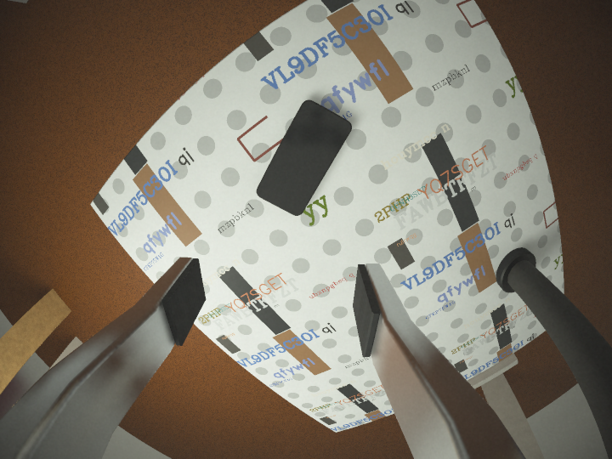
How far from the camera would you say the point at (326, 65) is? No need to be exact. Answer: Approx. 12 inches.
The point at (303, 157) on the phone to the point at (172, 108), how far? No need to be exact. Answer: Approx. 8 inches.
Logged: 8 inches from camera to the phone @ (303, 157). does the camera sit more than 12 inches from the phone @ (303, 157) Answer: No.
